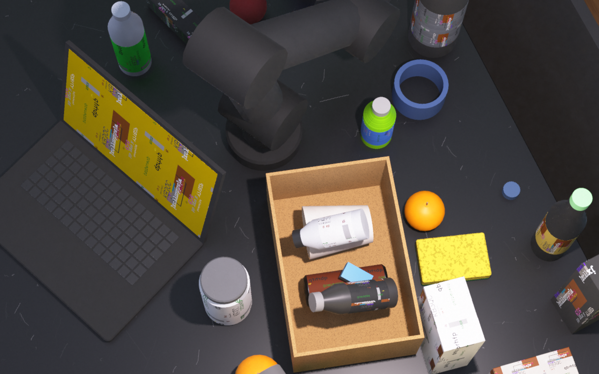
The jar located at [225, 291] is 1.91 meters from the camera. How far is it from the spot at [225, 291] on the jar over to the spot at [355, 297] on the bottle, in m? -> ~0.22 meters
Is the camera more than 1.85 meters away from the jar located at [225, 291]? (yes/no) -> Yes
